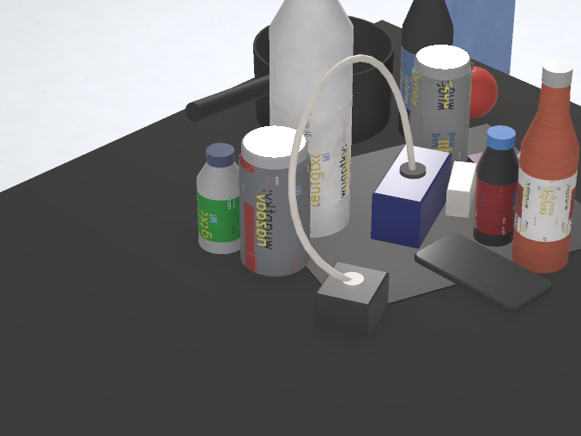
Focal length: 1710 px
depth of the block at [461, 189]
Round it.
The camera is 1.9 meters from the block at [461, 189].
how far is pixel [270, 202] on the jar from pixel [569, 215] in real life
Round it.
About 0.3 meters.
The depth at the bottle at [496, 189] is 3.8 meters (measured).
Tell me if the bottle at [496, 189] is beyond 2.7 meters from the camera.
Yes
